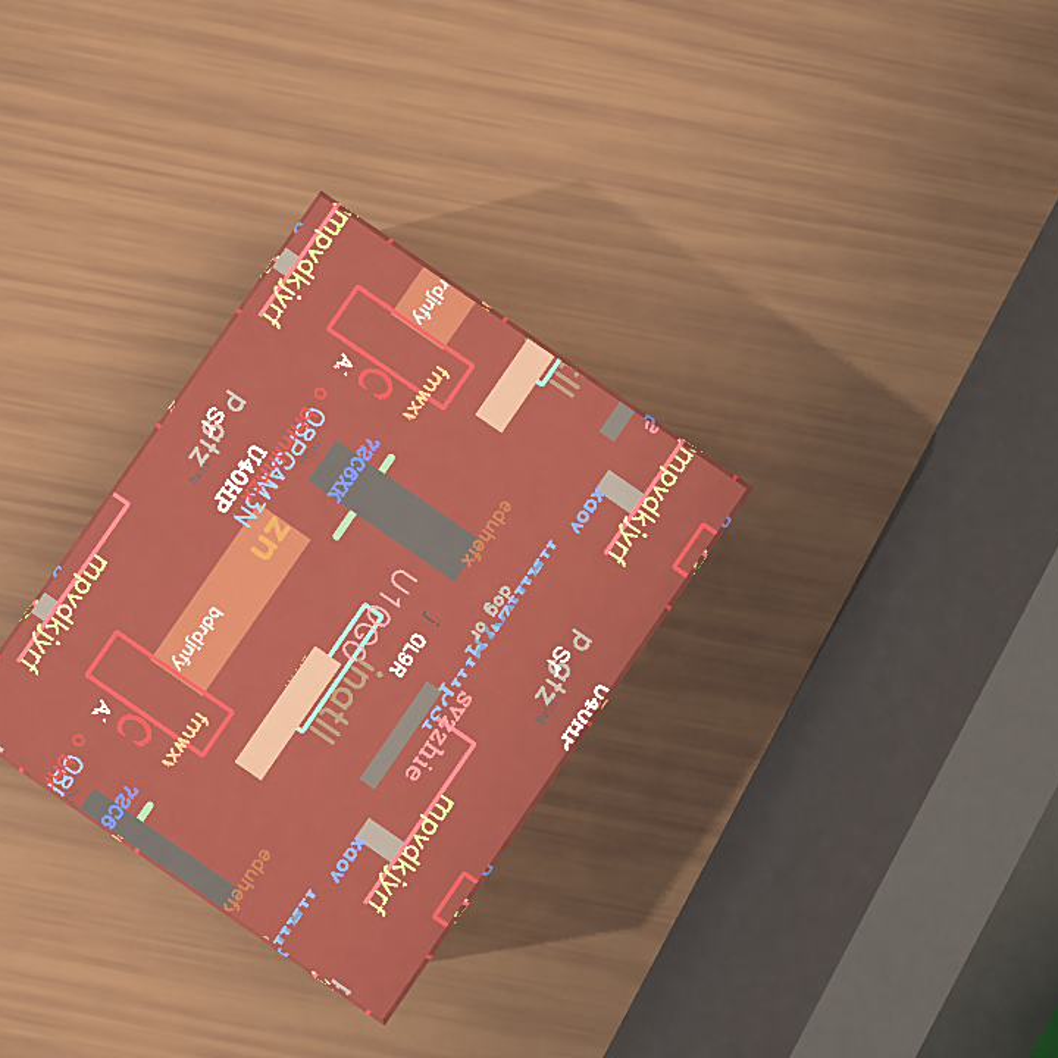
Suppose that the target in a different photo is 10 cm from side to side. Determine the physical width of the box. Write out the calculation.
Depth ≈ 18.8 cm
Endpoints: (135, 454), (568, 756)
Span in the image = √((568 - 135)² + (756 - 454)²) = 528 px
Focal length ≈ 1350 px
Physical span = depth × span in the image / focal length = 18.8 × 528 / 1350 = 7.4 cm
